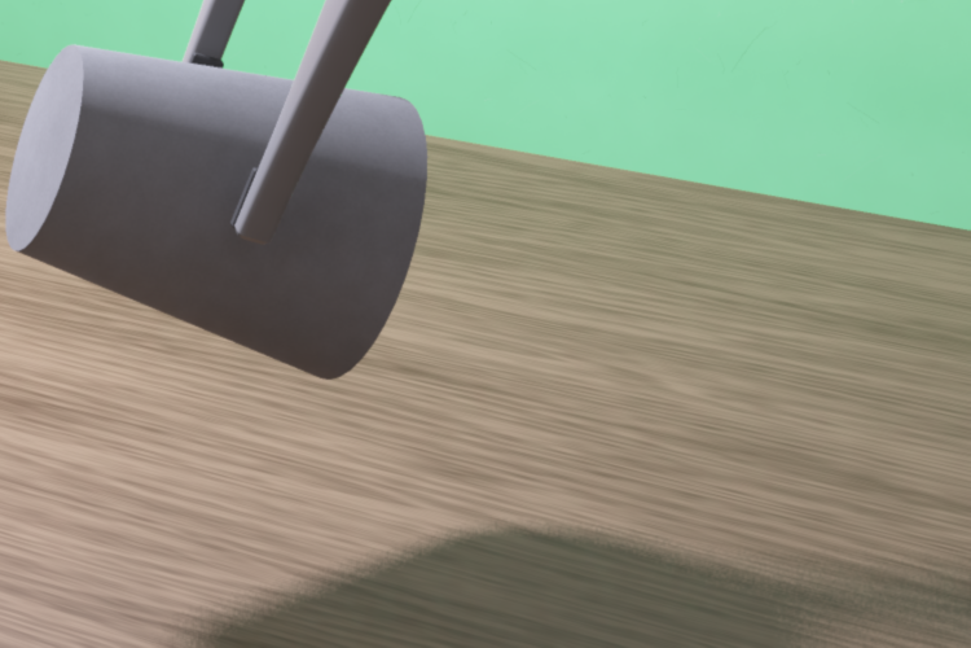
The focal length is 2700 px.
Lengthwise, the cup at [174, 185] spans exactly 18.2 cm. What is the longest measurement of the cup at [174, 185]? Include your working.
Real size ~ 18.2 cm, as given
There's nothing to calculate: the length is 18.2 cm.
